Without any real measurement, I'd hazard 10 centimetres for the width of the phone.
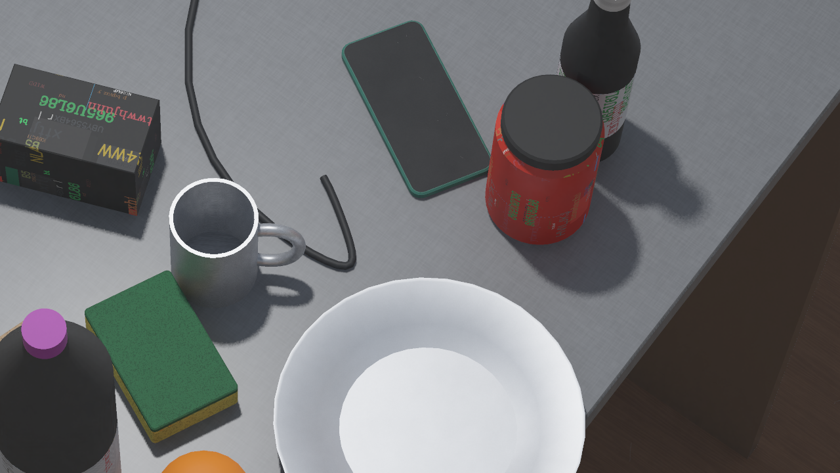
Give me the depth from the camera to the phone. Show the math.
True size ≈ 7.2 cm
Opposite edges: (377, 128), (455, 89)
Size in the image = √((455 − 377)² + (128 − 89)²) = 87 px
Focal length ≈ 3260 px
Distance = focal length × true size / size in the image = 3260 × 7.2 / 87 = 269.8 cm
